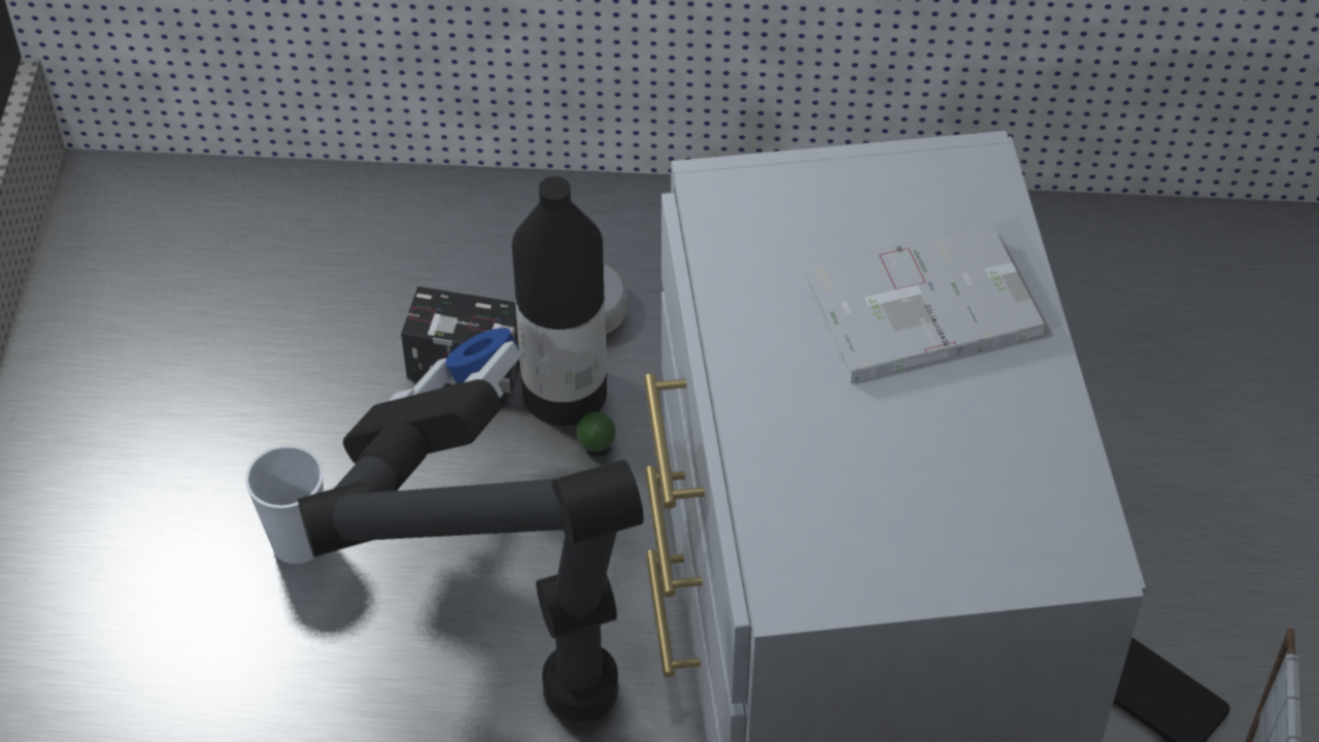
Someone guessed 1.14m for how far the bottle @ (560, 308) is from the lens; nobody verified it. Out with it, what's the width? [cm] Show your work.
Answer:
Distance: about 234.8 cm
Edge pixels: (516, 302), (604, 299)
Size in pixels = sqrt((604 - 516)^2 + (302 - 299)^2) = 88 px
Focal length: about 2410 px
Actual size = distance * size in pixels / focal length = 234.8 * 88 / 2410 = 8.6 cm
